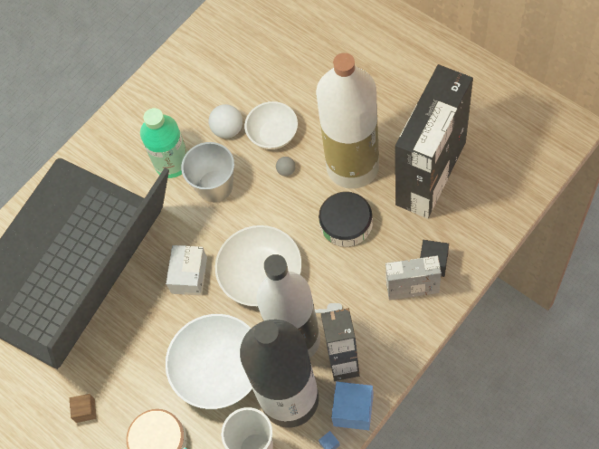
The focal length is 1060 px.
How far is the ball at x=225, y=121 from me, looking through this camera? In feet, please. 5.7 ft.
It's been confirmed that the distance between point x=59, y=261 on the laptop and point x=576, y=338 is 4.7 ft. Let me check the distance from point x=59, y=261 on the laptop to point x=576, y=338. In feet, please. You said it's 4.7 ft.
